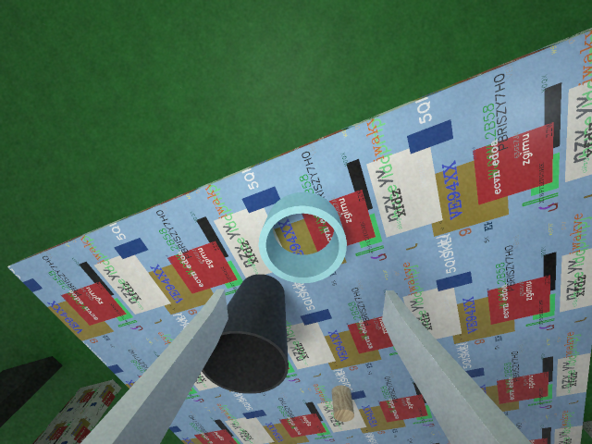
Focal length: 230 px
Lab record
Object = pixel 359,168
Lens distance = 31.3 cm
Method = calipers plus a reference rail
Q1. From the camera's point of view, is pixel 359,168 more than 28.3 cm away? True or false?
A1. True.

